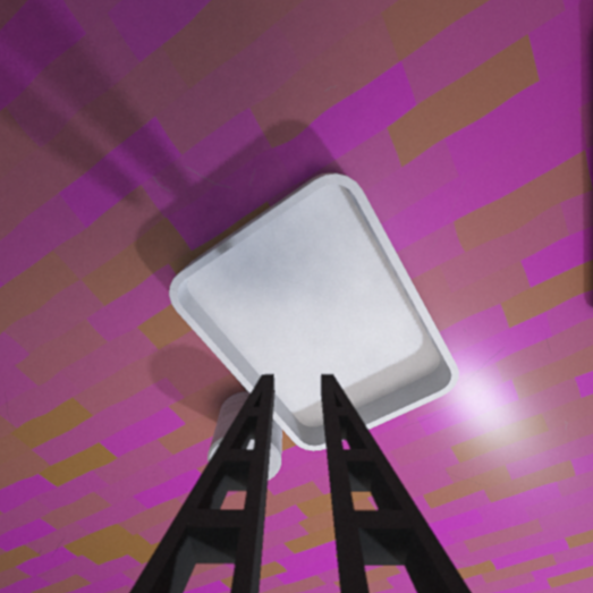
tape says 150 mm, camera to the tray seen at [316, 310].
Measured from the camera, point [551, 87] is 116 mm away.
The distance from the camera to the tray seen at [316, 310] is 150 mm.
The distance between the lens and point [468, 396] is 177 mm.
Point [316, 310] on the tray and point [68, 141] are 128 mm apart.
